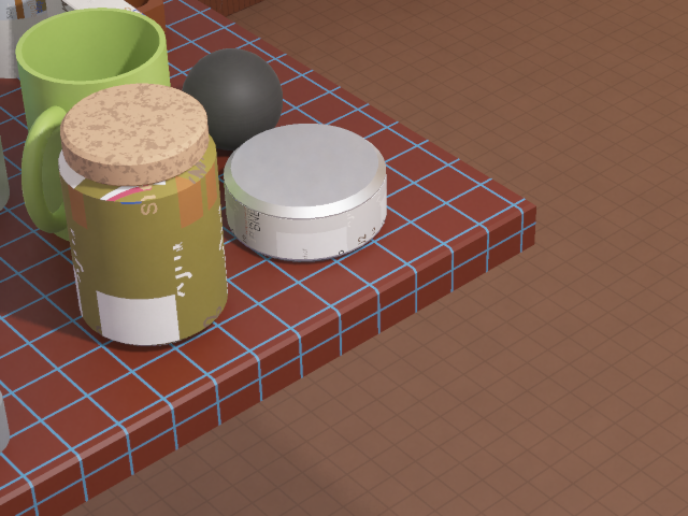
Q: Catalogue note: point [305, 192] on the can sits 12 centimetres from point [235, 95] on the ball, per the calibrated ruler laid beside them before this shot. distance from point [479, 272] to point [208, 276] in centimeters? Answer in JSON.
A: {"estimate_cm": 23}
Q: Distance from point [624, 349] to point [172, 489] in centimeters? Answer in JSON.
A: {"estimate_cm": 70}
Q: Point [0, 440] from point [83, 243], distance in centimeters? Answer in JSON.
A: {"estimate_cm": 14}
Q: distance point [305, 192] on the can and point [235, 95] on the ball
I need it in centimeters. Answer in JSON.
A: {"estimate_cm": 12}
